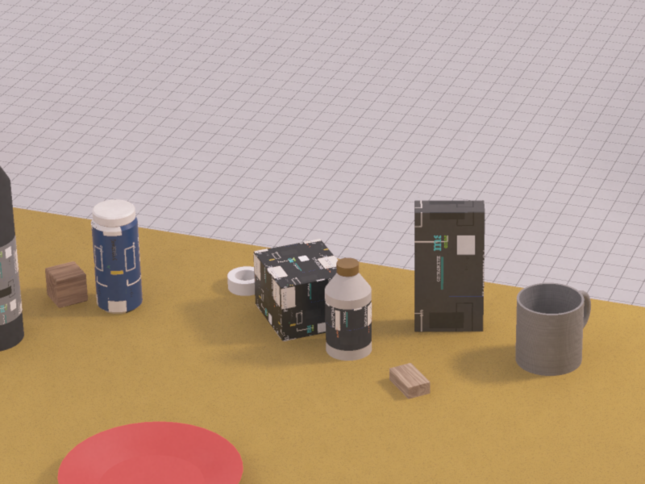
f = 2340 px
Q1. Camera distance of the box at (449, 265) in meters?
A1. 3.14 meters.

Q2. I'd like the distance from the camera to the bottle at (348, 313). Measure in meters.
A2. 3.1 meters.

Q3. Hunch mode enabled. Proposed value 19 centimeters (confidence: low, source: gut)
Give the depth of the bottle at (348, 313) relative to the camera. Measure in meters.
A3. 3.1 meters.

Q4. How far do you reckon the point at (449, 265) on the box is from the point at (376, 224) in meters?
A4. 1.97 meters.

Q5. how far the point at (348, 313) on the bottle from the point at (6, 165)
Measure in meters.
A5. 2.46 meters.

